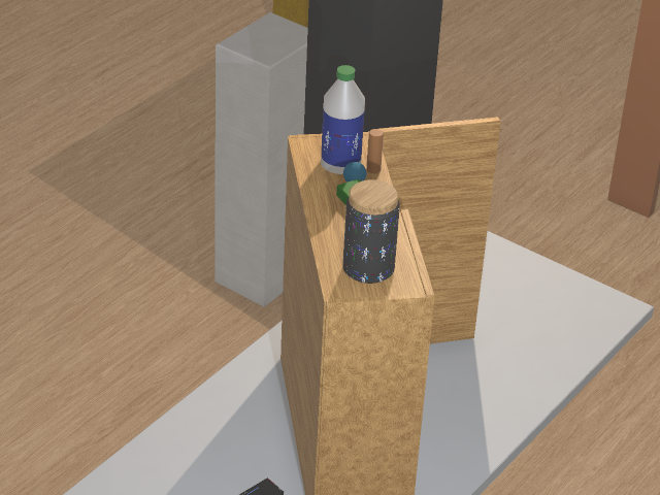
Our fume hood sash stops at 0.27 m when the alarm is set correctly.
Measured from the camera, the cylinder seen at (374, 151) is 2.87 m away.
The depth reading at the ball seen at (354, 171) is 2.84 m.
